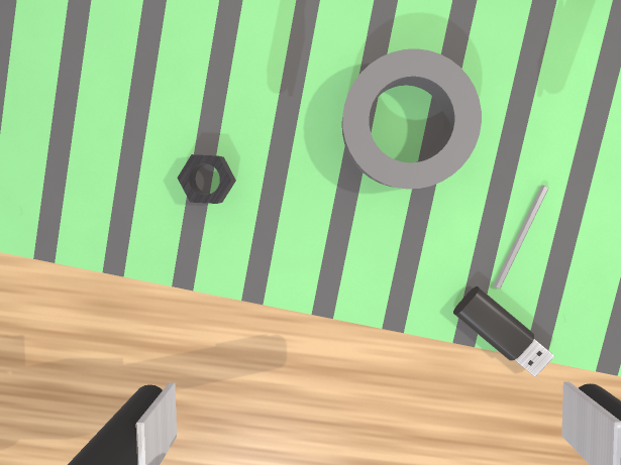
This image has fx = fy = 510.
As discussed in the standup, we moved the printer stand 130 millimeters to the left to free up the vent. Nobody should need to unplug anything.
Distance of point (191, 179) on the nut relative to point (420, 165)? 92 millimeters
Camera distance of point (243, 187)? 217 millimeters
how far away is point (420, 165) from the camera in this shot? 194 millimeters
